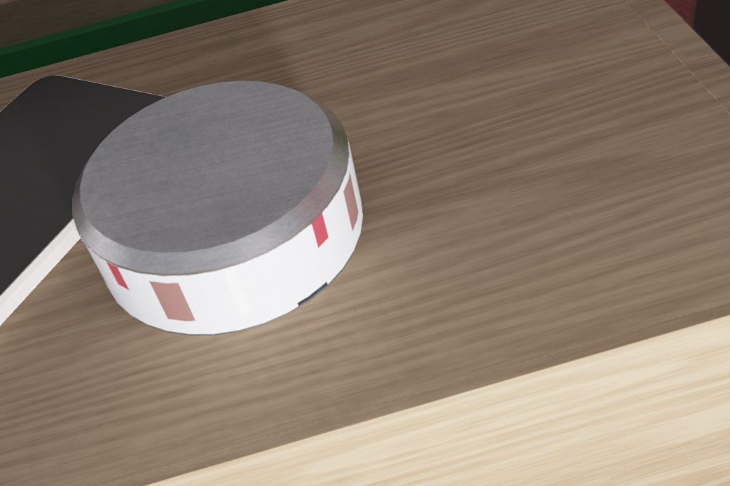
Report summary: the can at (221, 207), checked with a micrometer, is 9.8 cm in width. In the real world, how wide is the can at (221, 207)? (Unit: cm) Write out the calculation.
Actual span = 9.8 cm (your figure)
There's nothing to calculate: the width is 9.8 cm.
